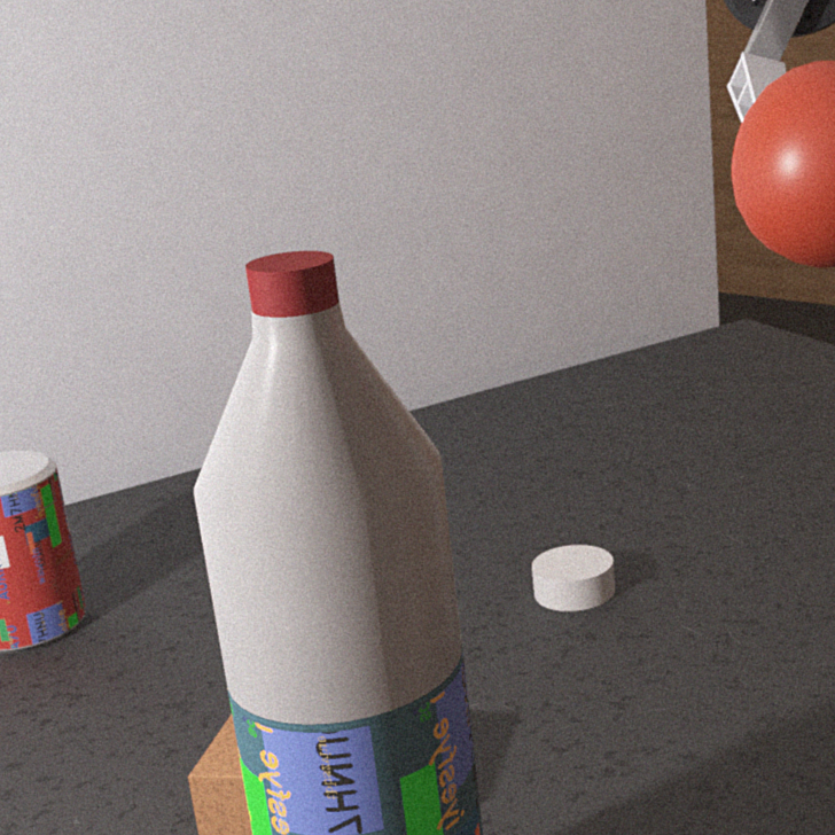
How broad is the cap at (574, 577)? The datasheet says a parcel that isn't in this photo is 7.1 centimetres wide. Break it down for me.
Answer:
Depth: about 90.4 cm
Endpoints: (533, 581), (613, 575)
Span in pixels = sqrt((613 - 533)^2 + (581 - 575)^2) = 80 px
Focal length: about 1430 px
True span = depth * span in pixels / focal length = 90.4 * 80 / 1430 = 5.1 cm
